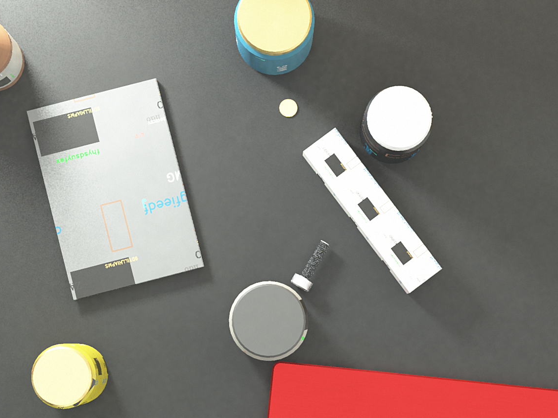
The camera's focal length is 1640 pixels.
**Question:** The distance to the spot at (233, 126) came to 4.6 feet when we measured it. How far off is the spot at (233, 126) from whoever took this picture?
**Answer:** 4.6 feet

